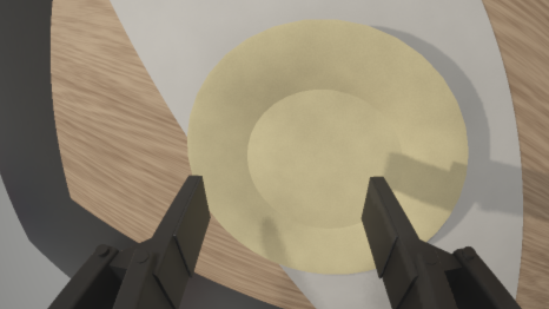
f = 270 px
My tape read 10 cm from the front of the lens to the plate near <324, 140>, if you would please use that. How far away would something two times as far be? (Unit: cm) 20
